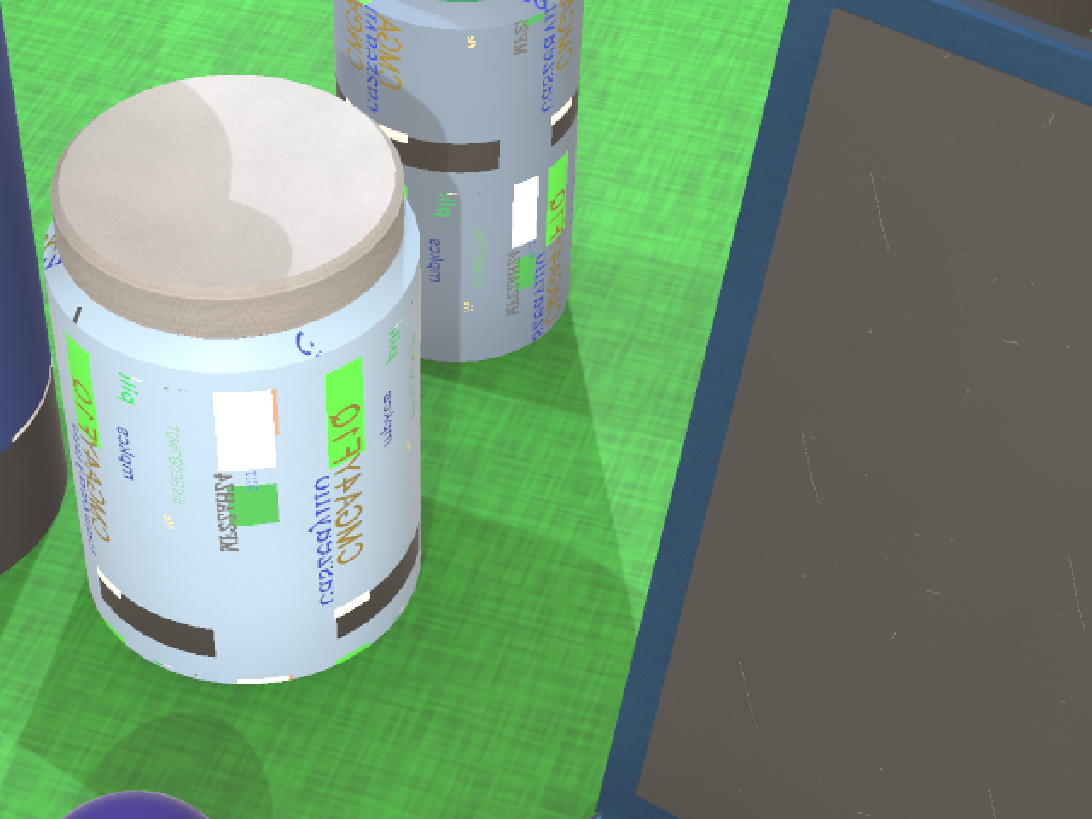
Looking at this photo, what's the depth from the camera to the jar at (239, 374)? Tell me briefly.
0.546 m from the camera.

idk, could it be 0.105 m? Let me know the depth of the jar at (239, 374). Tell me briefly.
Looks like 0.546 m.

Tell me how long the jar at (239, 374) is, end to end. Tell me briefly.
Probably 0.147 m.

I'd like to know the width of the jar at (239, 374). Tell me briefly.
0.083 m or so.

